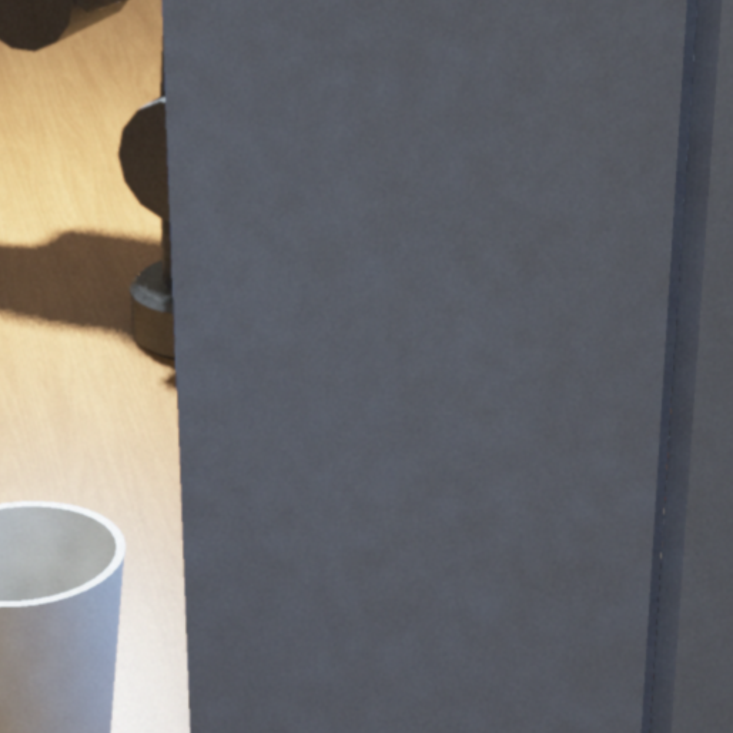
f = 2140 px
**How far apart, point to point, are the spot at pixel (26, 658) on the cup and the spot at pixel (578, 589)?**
238 mm

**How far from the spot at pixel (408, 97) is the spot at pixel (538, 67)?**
39 mm

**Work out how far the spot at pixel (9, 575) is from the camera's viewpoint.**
843 mm

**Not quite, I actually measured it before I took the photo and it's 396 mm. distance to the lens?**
396 mm

